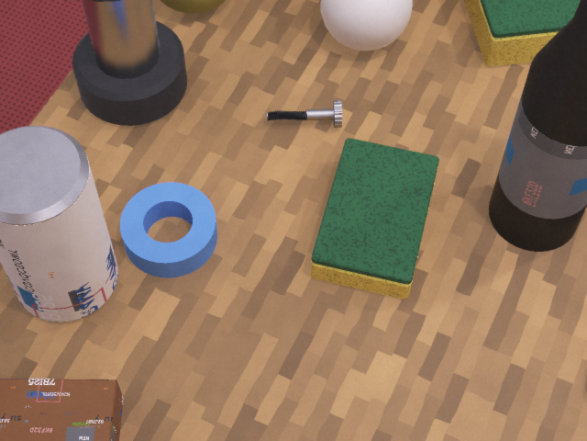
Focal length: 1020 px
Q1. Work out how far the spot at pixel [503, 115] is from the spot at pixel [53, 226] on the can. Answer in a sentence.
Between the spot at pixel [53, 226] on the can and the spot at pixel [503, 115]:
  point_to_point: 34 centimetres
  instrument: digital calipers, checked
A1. In the real scene, the spot at pixel [53, 226] on the can and the spot at pixel [503, 115] are separated by 34 centimetres, point to point.

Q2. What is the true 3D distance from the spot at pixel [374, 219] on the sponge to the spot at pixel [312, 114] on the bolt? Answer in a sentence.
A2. The straight-line distance between the spot at pixel [374, 219] on the sponge and the spot at pixel [312, 114] on the bolt is 10.3 centimetres.

